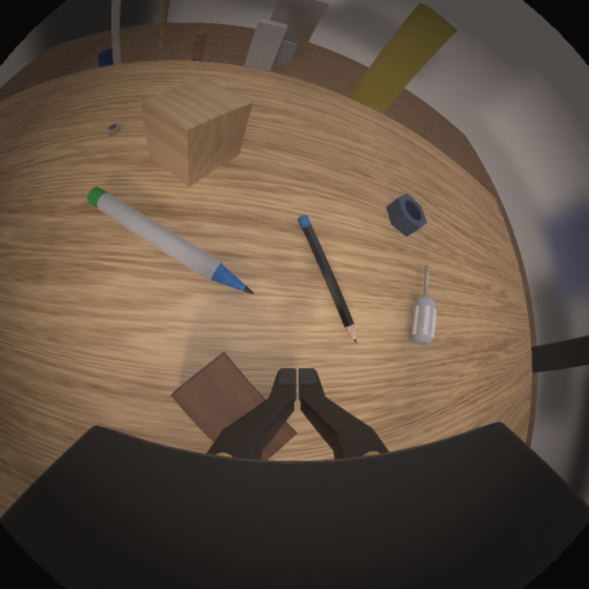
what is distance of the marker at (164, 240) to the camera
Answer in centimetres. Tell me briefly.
12.4 centimeters.
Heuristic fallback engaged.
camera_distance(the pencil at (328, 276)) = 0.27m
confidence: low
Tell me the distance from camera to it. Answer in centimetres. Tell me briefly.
16.5 centimeters from the camera.
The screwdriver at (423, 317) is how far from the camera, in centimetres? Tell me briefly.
Around 17.7 centimeters.
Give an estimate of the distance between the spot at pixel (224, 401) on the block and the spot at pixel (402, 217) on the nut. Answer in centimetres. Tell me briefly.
About 21.4 centimeters.
